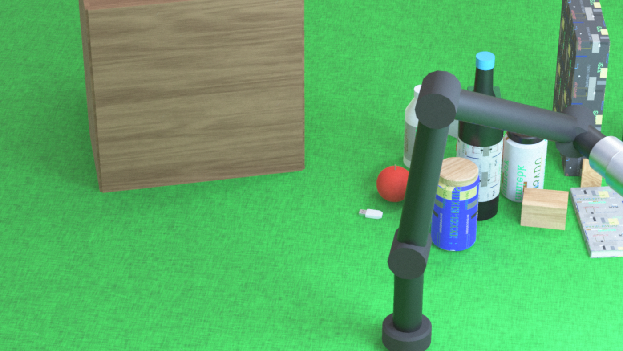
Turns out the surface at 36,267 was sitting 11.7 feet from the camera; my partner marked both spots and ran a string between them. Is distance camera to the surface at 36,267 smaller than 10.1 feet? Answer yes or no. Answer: No
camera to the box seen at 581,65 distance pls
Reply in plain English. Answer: Depth: 12.1 feet.
